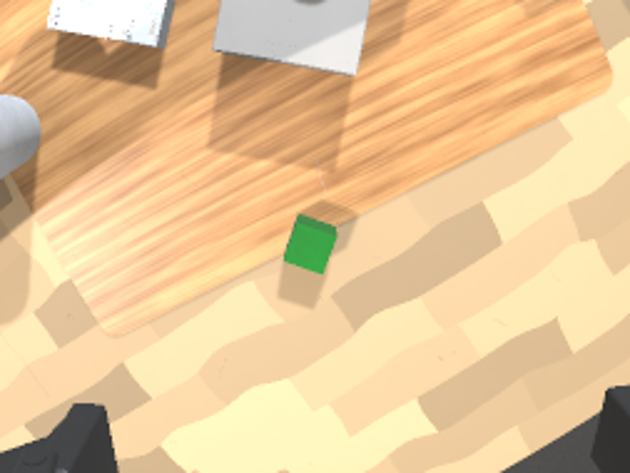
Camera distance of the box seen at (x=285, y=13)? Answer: about 12.5 inches
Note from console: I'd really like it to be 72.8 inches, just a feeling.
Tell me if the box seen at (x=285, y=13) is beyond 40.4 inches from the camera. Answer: no
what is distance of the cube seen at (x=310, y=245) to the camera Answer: about 15 inches
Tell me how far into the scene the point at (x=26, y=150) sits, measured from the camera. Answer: about 14.3 inches
